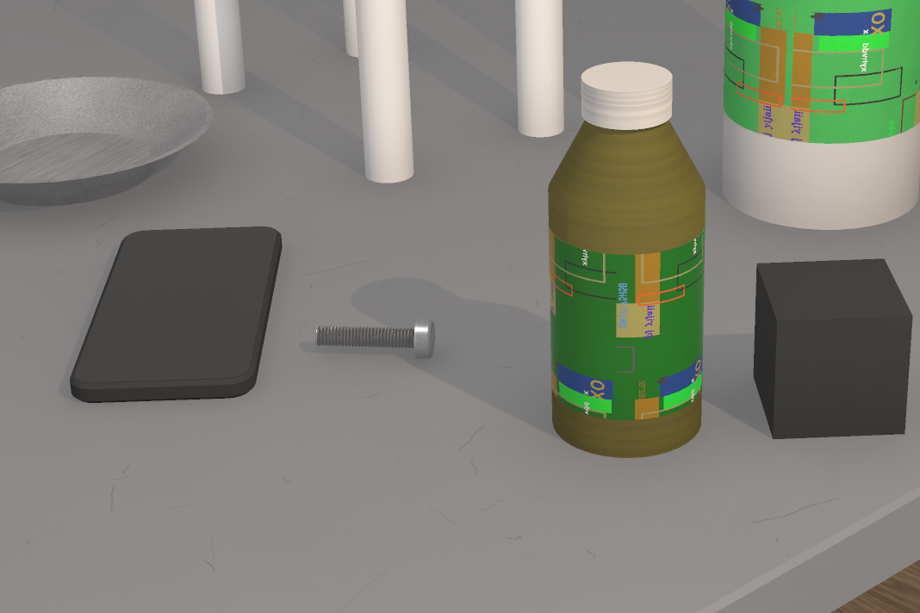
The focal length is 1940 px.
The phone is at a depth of 76 cm.
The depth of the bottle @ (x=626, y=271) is 64 cm.
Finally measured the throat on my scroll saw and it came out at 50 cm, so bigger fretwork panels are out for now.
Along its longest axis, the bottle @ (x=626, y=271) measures 14 cm.
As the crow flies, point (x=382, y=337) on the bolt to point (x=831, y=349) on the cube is 17 cm.
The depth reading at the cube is 66 cm.
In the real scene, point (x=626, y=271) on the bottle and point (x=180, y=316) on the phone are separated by 21 cm, point to point.
